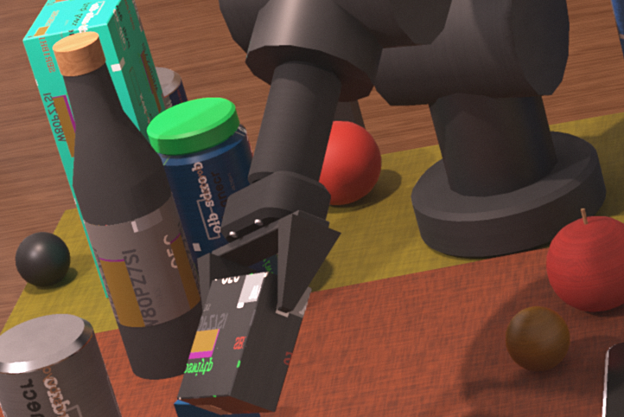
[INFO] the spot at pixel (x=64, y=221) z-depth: 2.2 m
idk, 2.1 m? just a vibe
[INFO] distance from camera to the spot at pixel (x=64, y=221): 2.2 m
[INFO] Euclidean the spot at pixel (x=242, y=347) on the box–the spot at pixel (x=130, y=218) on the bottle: 0.3 m
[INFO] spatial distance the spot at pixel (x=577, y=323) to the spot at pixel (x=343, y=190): 0.3 m
